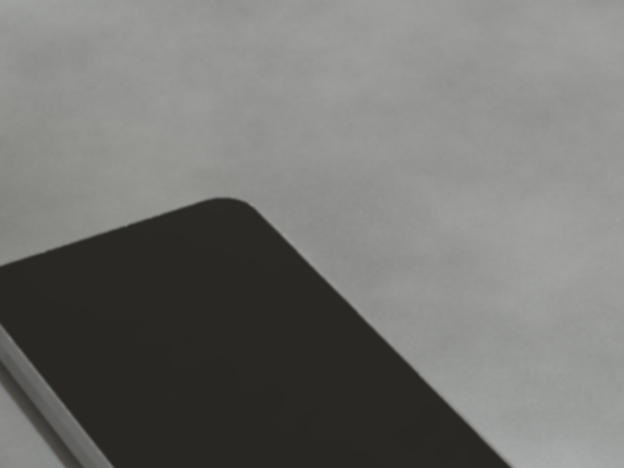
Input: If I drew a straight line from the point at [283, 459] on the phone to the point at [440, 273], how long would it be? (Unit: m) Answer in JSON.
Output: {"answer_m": 0.083}
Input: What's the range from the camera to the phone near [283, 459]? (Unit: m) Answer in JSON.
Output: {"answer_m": 0.469}
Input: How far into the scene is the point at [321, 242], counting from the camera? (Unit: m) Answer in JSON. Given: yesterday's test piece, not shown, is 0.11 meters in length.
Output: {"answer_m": 0.543}
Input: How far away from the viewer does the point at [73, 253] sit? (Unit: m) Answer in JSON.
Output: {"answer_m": 0.525}
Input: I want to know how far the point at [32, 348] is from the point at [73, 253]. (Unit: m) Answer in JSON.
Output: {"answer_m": 0.035}
